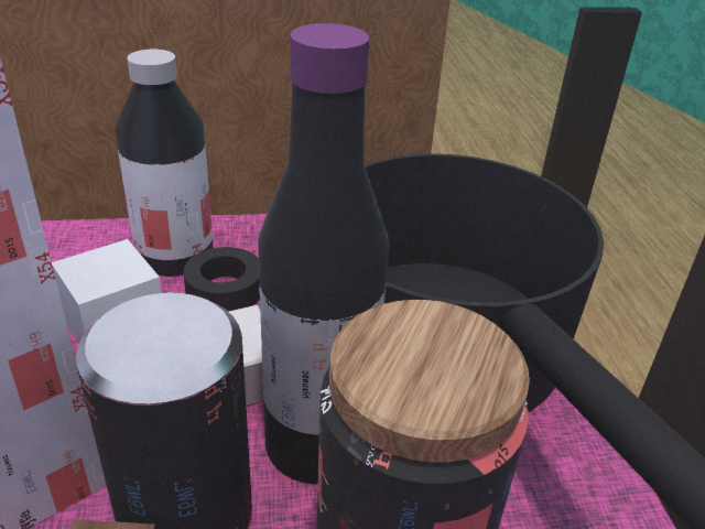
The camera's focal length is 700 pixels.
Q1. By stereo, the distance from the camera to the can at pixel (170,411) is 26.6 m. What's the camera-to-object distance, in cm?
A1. It looks closer to 26.6 centimeters, so I'd double-check that 26.6 m.

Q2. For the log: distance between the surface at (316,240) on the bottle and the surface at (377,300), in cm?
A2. 4.7 centimeters

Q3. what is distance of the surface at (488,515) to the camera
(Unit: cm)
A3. 25.7 centimeters

